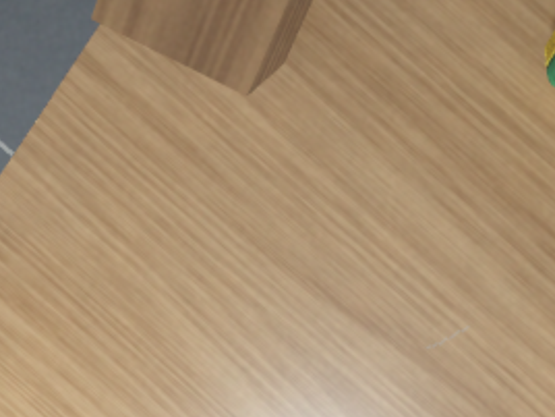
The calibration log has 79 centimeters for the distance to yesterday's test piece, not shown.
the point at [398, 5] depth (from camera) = 22.4 centimeters
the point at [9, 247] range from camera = 27.6 centimeters
